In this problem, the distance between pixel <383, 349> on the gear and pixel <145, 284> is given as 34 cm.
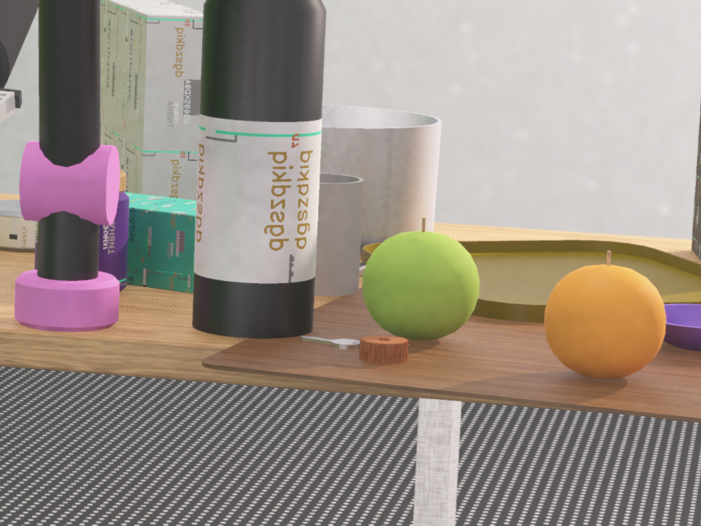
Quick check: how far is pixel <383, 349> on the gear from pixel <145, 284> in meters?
0.34 metres.
